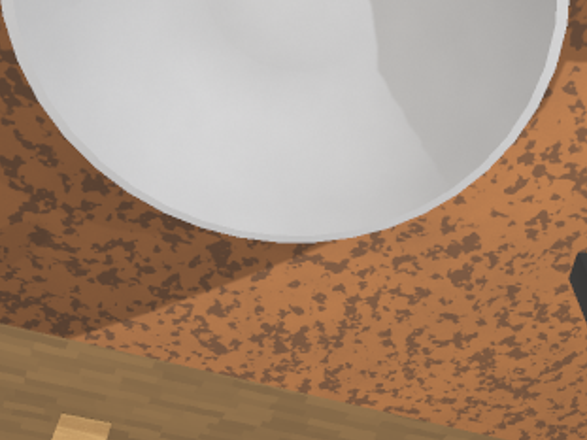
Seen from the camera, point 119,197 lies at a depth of 24.5 cm.
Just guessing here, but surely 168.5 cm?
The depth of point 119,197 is 24.5 cm.
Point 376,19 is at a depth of 18.4 cm.
